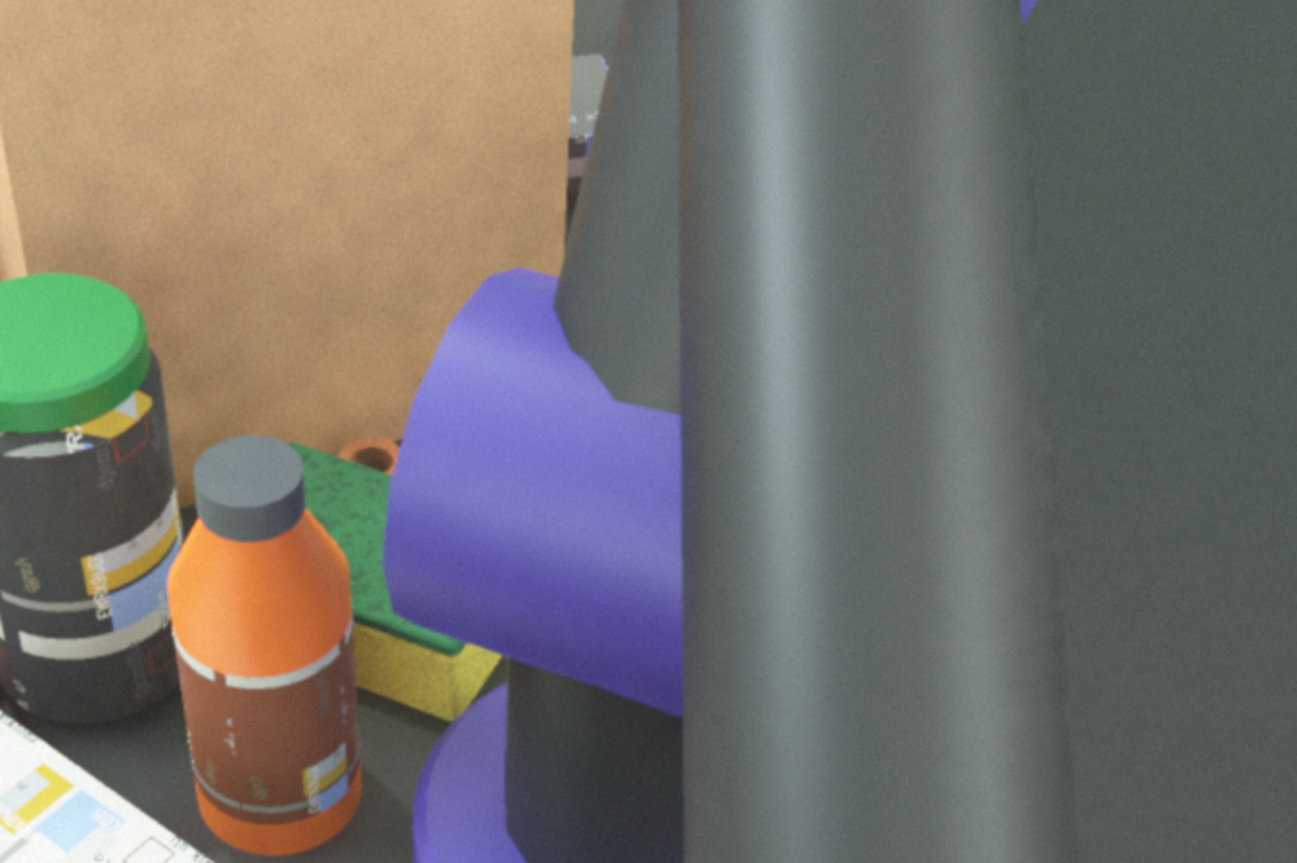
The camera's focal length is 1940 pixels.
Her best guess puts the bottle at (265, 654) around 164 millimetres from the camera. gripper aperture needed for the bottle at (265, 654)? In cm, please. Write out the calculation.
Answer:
Depth ≈ 55.8 cm
Opposite edges: (177, 651), (351, 639)
Span in the image = √((351 − 177)² + (651 − 639)²) = 174 px
True span = depth × span in the image ÷ focal length = 55.8 × 174 ÷ 1940 = 5.0 cm
